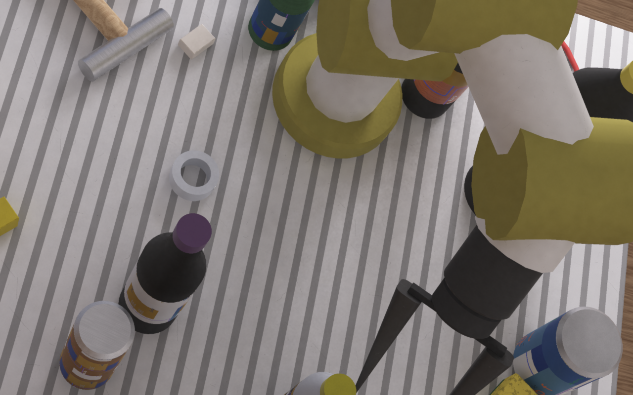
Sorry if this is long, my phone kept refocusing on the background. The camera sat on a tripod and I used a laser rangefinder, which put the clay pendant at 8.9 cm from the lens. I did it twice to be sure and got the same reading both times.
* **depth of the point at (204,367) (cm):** 122.3
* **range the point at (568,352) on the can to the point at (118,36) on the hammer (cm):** 56.7
